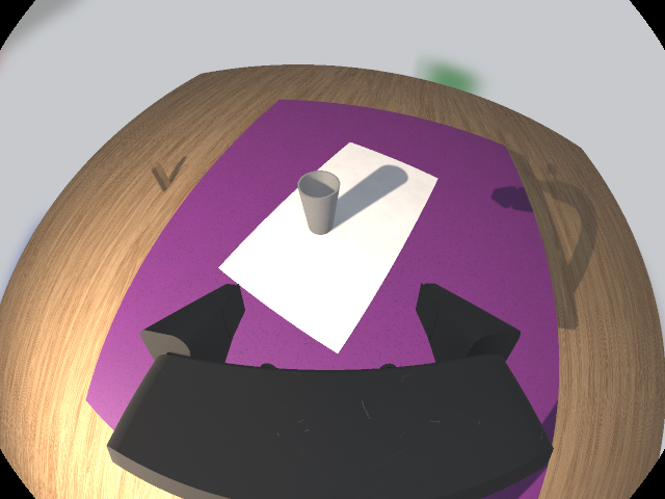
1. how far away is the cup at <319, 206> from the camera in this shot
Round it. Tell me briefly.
Roughly 39 cm.
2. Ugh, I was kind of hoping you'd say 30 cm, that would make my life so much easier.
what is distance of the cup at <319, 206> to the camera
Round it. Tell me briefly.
About 39 cm.
